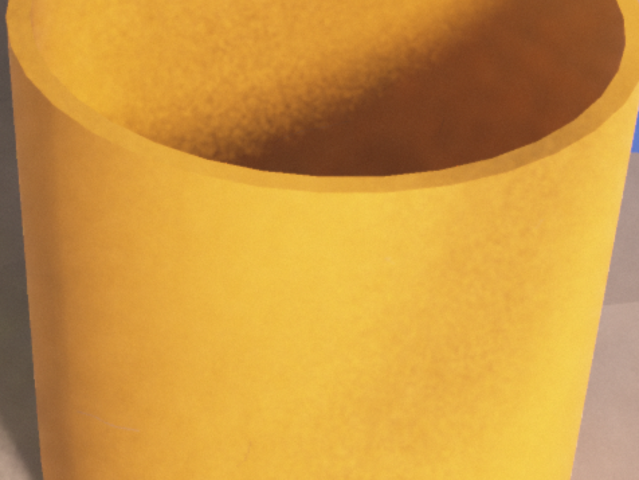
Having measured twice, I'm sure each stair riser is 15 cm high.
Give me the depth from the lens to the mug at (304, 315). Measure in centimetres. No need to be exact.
19 cm.

